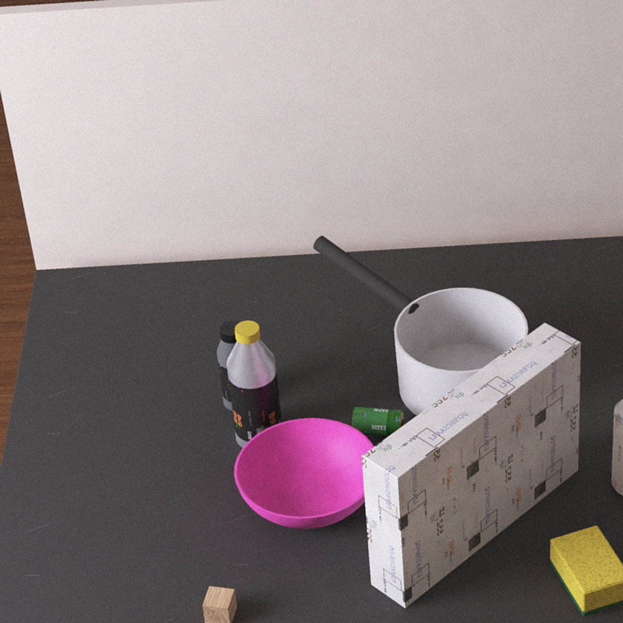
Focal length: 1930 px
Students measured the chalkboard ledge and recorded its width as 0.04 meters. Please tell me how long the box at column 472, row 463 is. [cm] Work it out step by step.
Depth ≈ 224.4 cm
Edges: (368, 544), (579, 375)
Apparent size = √((579 − 368)² + (544 − 375)²) = 270 px
Real size = depth × apparent size ÷ focal length = 224.4 × 270 ÷ 1930 = 31.4 cm
